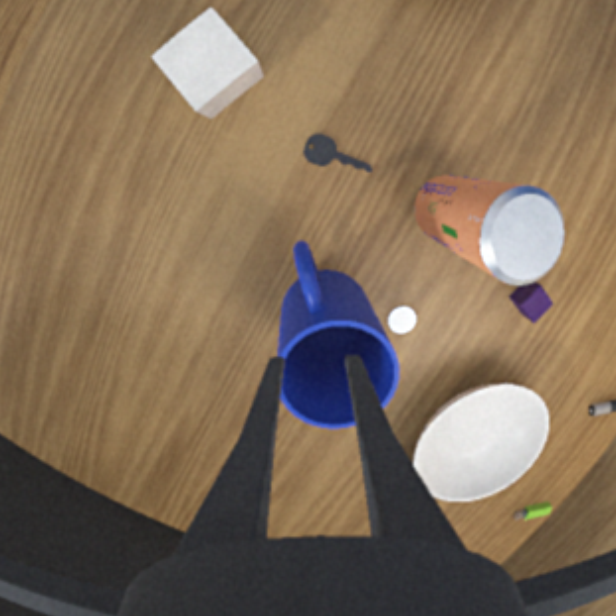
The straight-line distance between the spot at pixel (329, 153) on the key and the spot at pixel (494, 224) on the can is 15.3 centimeters.
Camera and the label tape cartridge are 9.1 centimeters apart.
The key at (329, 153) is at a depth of 30.1 centimeters.
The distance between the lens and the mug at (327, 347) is 35.3 centimeters.
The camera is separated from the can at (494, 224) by 19.1 centimeters.
